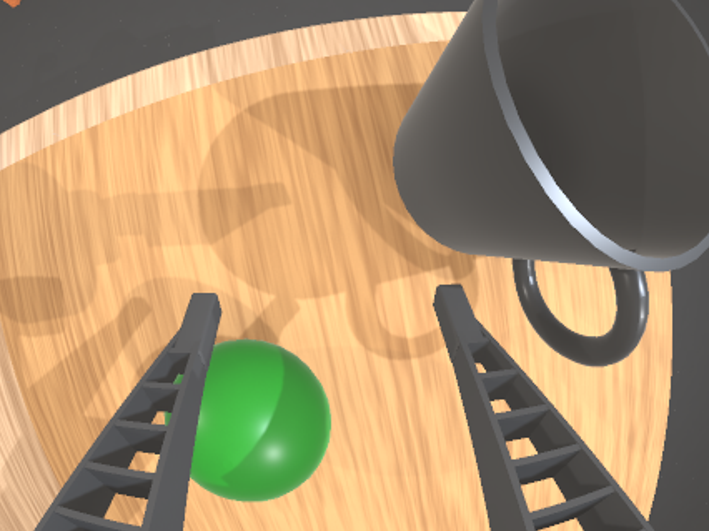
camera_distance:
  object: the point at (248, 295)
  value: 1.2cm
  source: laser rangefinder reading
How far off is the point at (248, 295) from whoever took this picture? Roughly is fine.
About 17cm, going by the photo. Is 1.2cm a typo?

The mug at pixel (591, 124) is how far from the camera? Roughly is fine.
13cm.

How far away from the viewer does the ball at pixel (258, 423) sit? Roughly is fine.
11cm.

